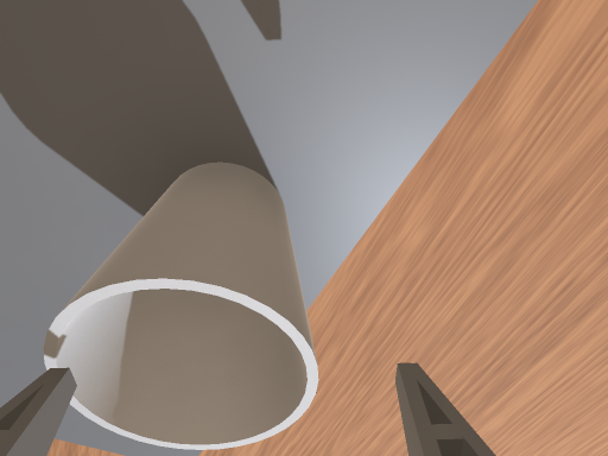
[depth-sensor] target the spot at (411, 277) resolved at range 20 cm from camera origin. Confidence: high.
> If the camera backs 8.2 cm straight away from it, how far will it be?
28.2 cm
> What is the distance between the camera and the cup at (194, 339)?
16 cm
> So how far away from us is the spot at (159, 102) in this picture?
15.3 cm
